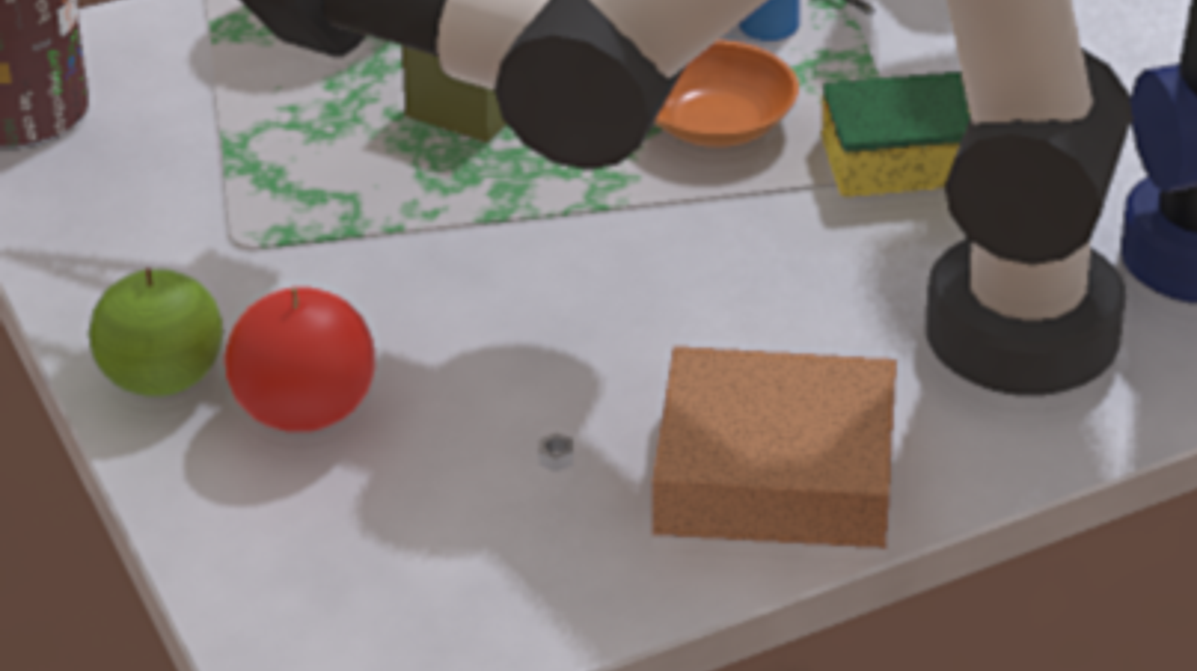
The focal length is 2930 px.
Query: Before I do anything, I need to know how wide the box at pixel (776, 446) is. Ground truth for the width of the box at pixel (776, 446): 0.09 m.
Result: 0.09 m.
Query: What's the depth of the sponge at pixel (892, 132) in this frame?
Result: 1.32 m.
